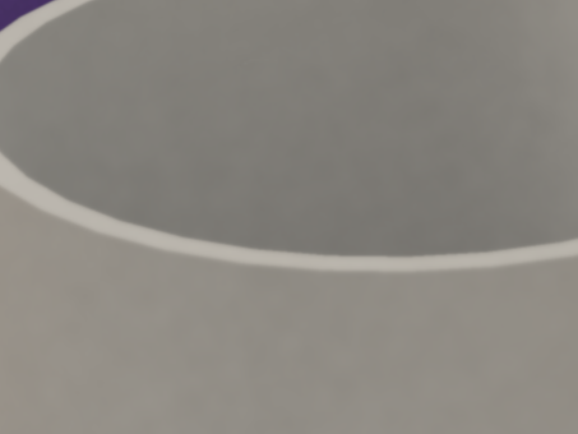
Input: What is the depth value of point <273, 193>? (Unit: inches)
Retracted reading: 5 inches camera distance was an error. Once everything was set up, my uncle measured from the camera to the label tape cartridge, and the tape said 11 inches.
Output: 17.8 inches
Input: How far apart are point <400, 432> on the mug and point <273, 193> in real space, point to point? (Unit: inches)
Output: 3.2 inches
